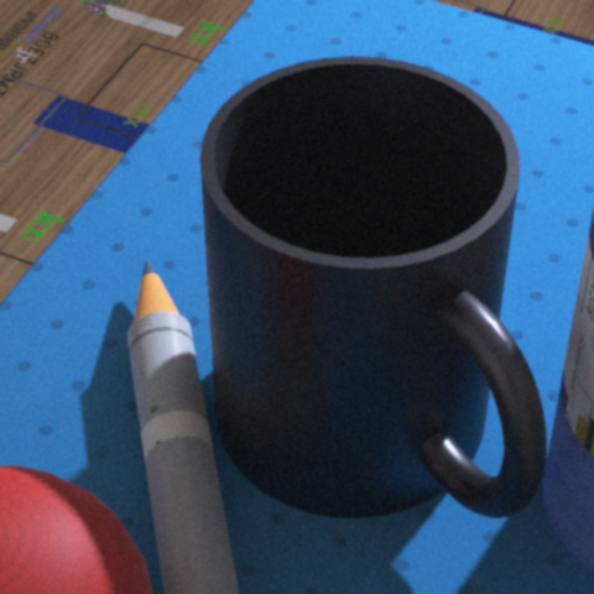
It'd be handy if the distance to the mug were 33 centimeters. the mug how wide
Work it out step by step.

Distance ≈ 37.3 cm
Edge pixels: (208, 300), (503, 282)
Apparent size = sqrt((503 - 208)^2 + (300 - 282)^2) = 296 px
Focal length ≈ 1560 px
Actual size = distance * apparent size / focal length = 37.3 * 296 / 1560 = 7.1 cm
